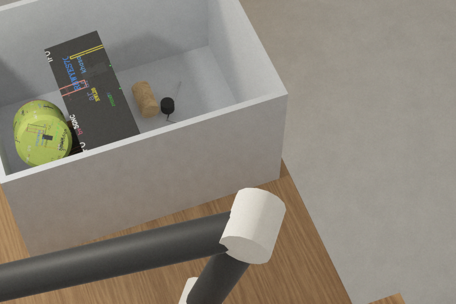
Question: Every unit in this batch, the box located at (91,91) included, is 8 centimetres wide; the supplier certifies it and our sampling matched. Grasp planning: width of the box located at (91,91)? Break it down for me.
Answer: Physical size: about 8.0 cm (your figure)
No estimate is needed, so the answer is 8.0 cm.
